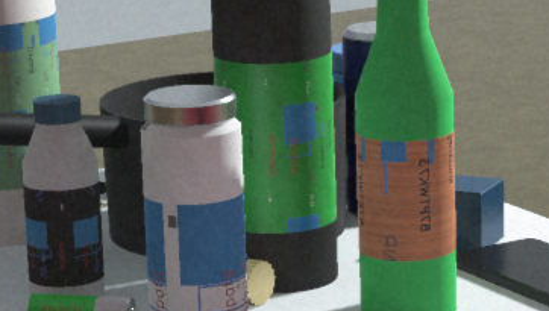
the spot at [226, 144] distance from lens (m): 1.53
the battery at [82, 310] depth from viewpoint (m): 1.59
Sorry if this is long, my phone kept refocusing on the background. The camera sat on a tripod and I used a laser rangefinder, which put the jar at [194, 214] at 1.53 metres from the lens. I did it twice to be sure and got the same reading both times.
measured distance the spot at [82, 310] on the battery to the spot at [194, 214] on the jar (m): 0.11
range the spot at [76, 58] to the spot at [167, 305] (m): 5.04
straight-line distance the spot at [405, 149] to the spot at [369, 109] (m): 0.03
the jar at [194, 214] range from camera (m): 1.53
